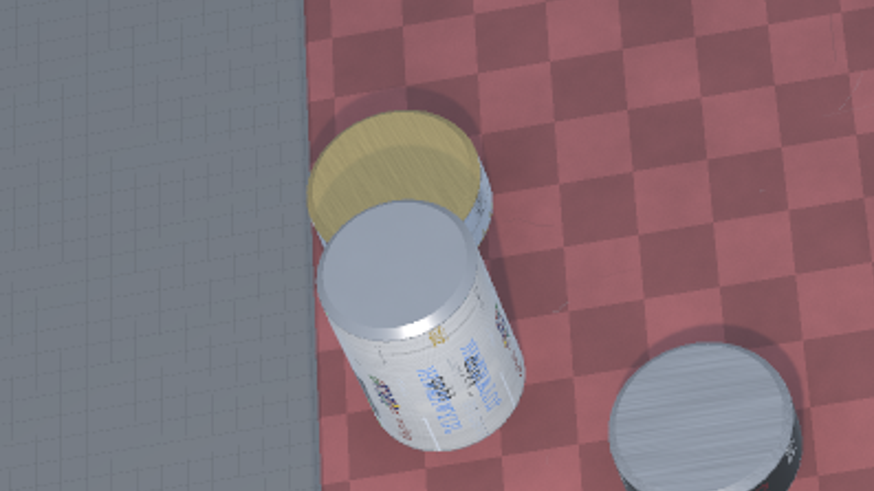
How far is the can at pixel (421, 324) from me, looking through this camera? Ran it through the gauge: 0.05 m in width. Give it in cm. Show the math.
Real span ~ 5.0 cm (from the question)
Edge pixels: (351, 360), (493, 291)
Apparent span = sqrt((493 - 351)**2 + (360 - 291)**2) = 158 px
Focal length ~ 4090 px
Depth = focal length * real span / apparent span = 4090 * 5.0 / 158 = 129.4 cm
